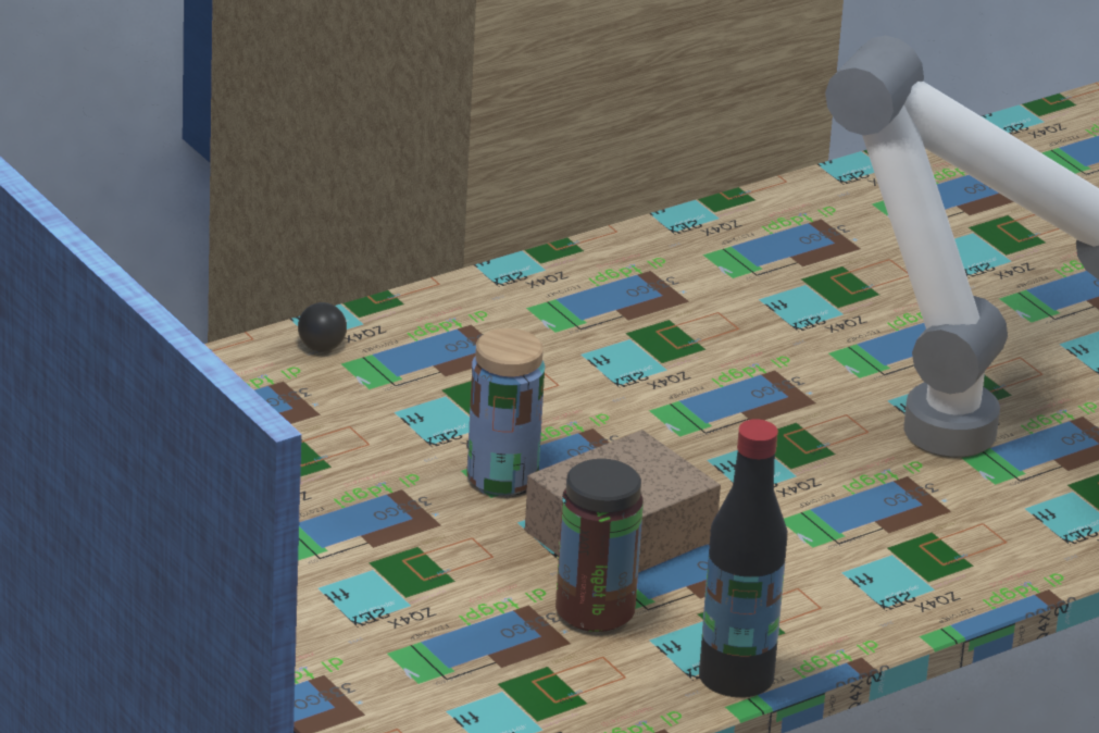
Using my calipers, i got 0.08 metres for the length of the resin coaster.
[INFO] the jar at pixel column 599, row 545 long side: 0.14 metres
